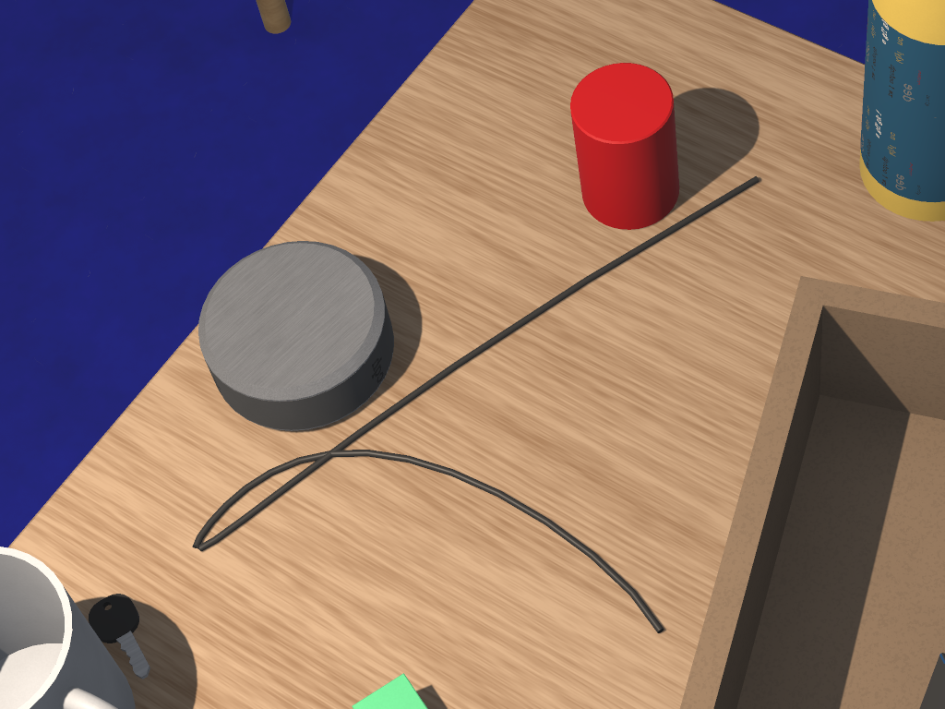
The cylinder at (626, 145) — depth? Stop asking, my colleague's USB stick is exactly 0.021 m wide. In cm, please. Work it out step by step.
Physical size ≈ 4.5 cm
Edges: (575, 150), (676, 142)
Apparent size = √((676 - 575)² + (150 - 142)²) = 101 px
Focal length ≈ 2040 px
Depth = focal length × physical size / apparent size = 2040 × 4.5 / 101 = 90.9 cm
